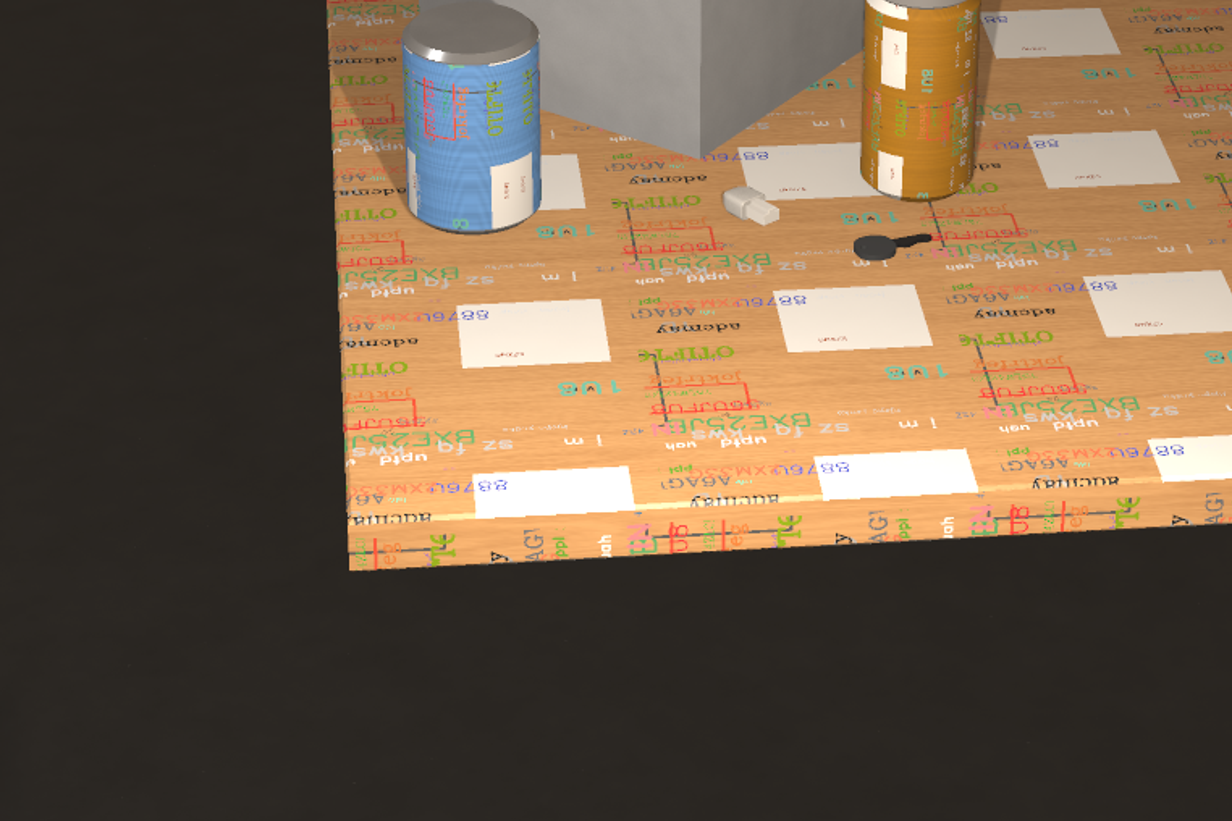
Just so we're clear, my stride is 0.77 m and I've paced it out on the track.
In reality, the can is 0.07 m wide.
